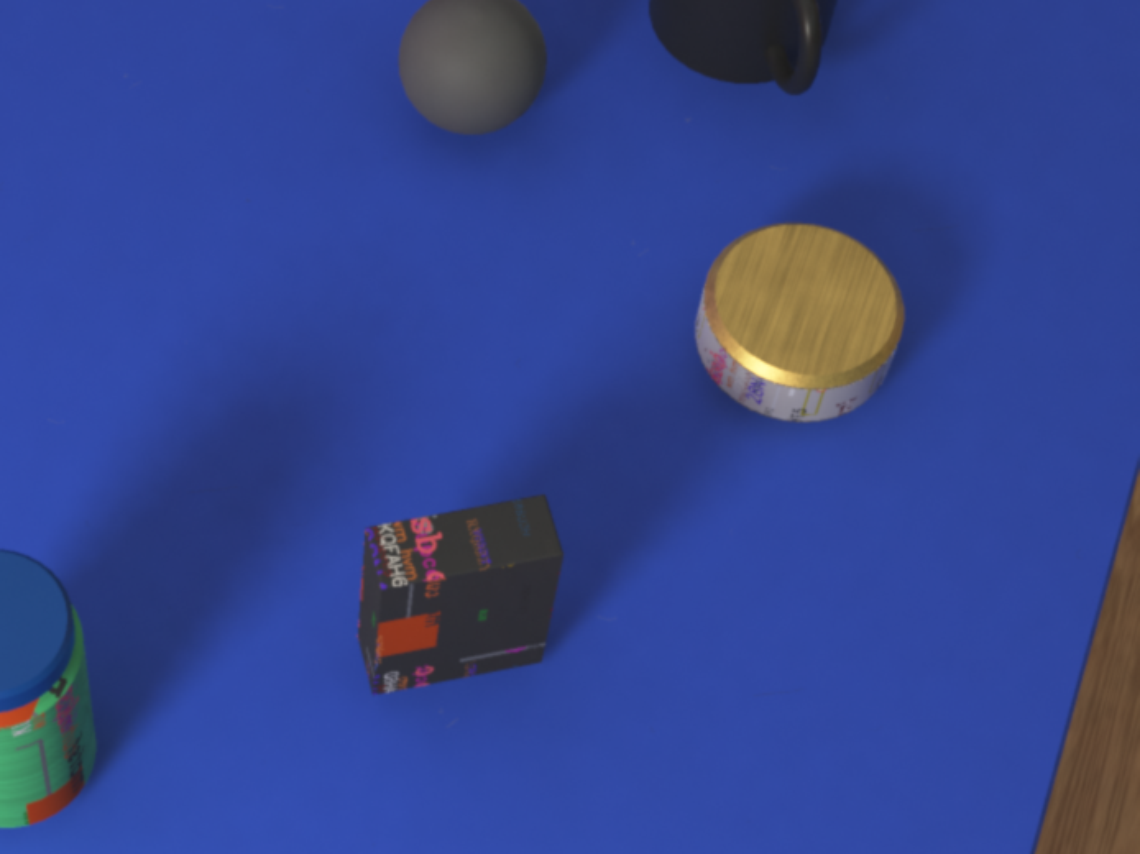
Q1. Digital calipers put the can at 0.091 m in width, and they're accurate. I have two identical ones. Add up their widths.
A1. 0.182 m

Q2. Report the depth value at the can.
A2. About 1.233 m

